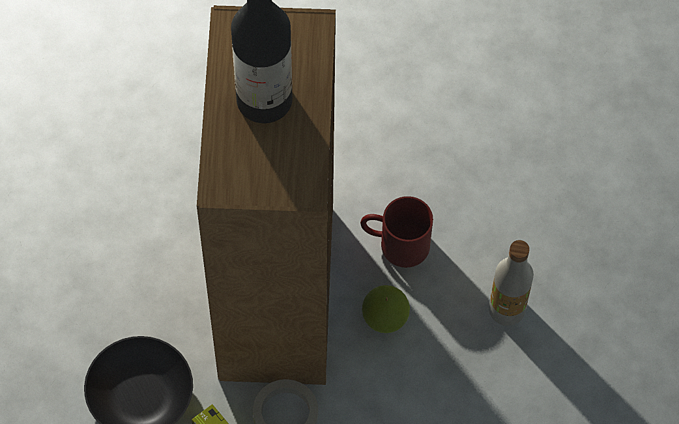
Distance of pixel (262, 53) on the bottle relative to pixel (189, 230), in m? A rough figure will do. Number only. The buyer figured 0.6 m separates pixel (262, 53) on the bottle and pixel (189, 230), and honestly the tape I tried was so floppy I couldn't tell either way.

0.8

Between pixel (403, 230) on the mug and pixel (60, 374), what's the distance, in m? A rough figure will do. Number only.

0.6

